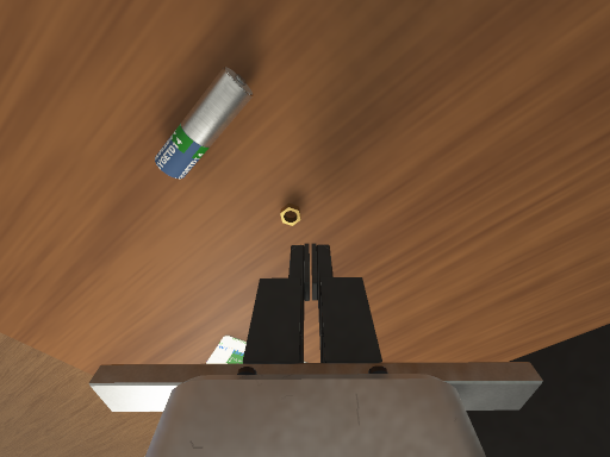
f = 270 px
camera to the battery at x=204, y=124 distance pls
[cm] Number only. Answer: 10.9
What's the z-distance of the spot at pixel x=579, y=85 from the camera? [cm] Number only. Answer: 11.5
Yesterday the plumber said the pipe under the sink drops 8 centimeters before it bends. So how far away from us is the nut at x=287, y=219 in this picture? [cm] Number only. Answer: 14.5
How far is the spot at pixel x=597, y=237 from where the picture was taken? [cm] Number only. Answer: 15.5
